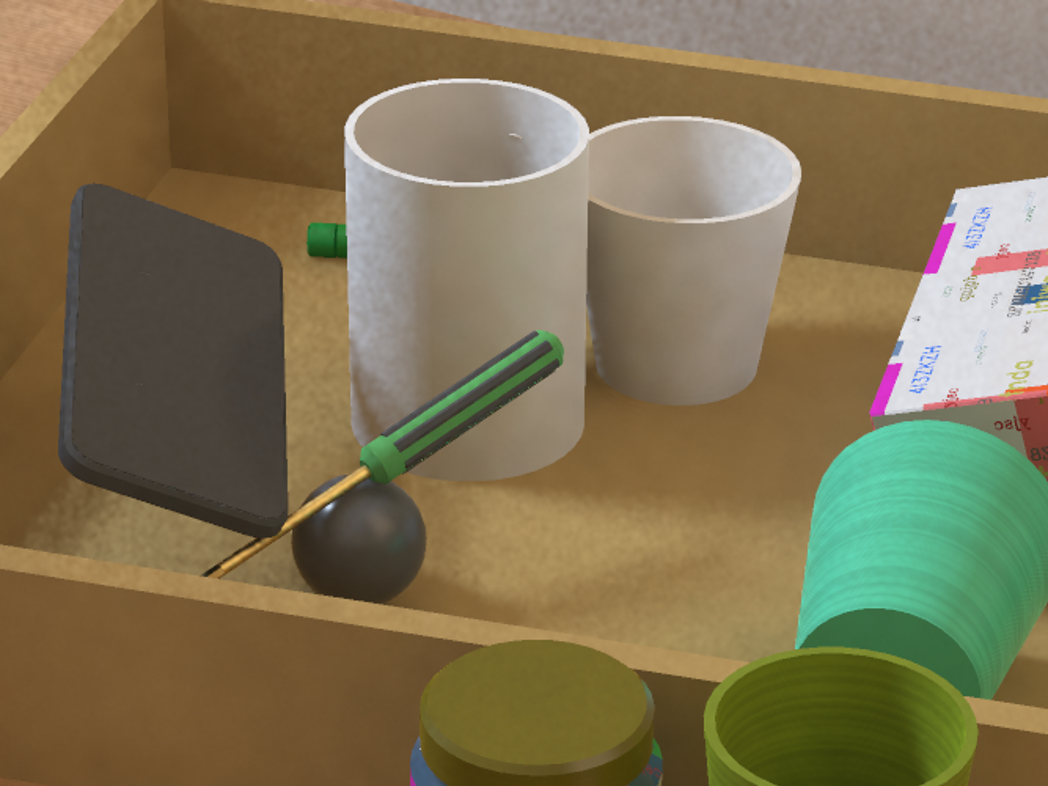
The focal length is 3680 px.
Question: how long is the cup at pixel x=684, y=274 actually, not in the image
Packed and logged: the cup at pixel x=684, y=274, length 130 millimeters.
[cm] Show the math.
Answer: Real size ≈ 13.0 cm (given)
No estimate is needed, so the answer is 13.0 cm.
